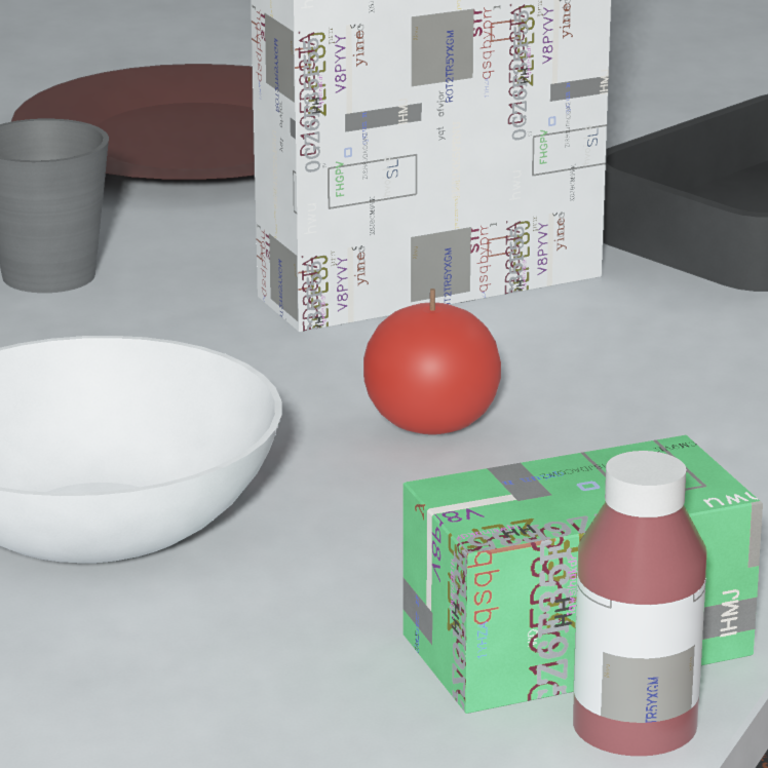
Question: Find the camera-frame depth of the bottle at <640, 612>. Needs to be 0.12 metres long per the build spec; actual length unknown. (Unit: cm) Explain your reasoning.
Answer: Actual size ~ 11.7 cm
Edge pixels: (634, 754), (646, 451)
Size in the image = sqrt((646 - 634)**2 + (754 - 451)**2) = 303 px
Focal length ~ 2780 px
Depth = focal length * actual size / size in the image = 2780 * 11.7 / 303 = 107.3 cm
